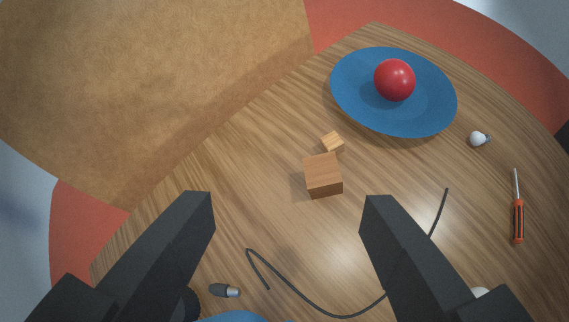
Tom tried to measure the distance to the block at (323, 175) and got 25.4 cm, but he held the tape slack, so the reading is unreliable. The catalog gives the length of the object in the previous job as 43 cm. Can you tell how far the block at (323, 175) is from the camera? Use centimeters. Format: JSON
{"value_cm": 18.8}

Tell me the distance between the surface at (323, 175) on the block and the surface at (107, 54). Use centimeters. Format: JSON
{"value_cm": 47.6}

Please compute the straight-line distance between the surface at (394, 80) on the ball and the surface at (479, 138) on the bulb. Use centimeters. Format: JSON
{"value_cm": 13.3}

